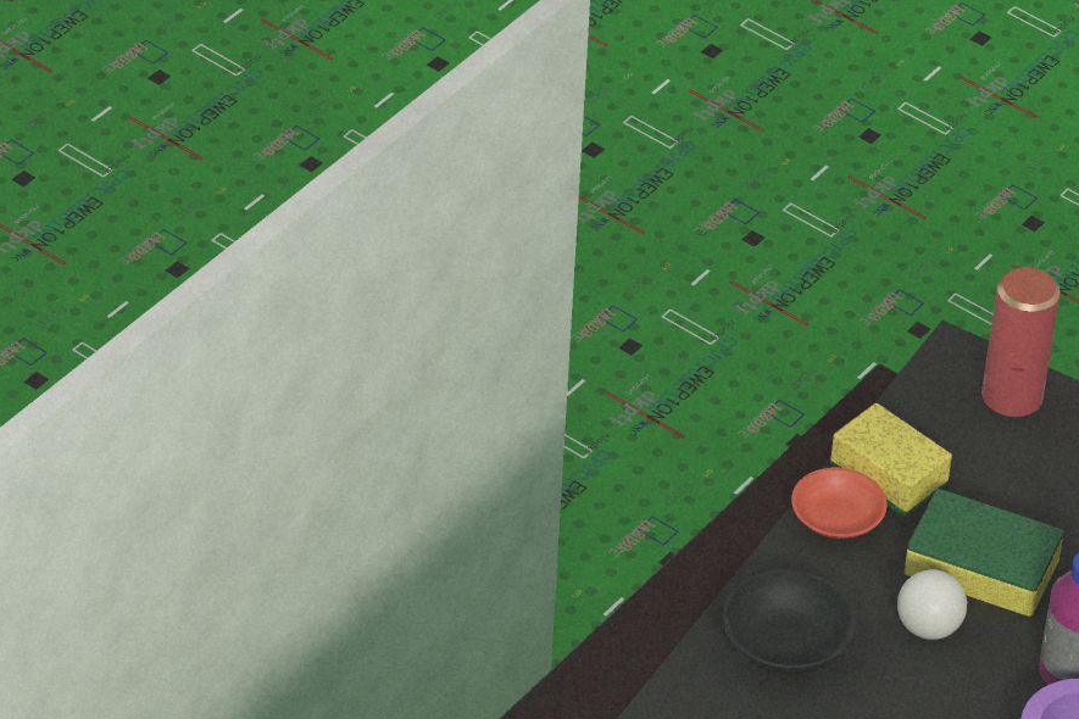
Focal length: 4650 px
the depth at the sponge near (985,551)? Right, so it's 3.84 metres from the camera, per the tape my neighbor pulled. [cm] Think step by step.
Depth = 384.0 cm, as given
So the depth is 384.0 cm.
